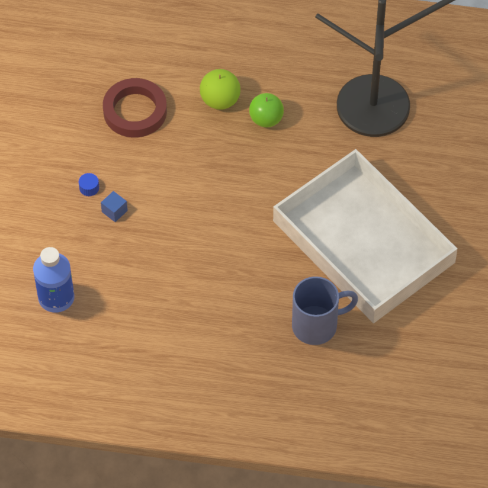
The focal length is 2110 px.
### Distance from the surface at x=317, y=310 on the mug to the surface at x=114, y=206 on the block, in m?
0.4 m

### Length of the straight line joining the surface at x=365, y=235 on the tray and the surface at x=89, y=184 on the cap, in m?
0.49 m

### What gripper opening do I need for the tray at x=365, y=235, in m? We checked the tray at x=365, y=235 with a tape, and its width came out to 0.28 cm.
That 0.28 cm doesn't fit this picture. I'd estimate 0.28 m.

